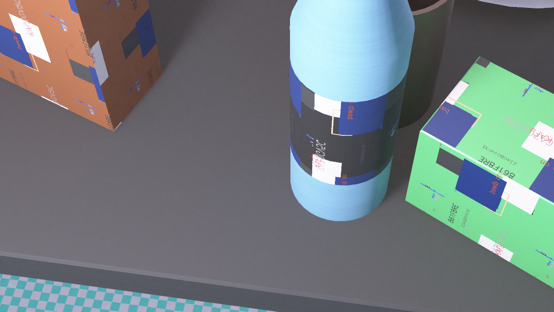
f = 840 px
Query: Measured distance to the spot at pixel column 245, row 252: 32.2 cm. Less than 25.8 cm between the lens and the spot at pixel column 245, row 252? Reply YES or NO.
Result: NO.
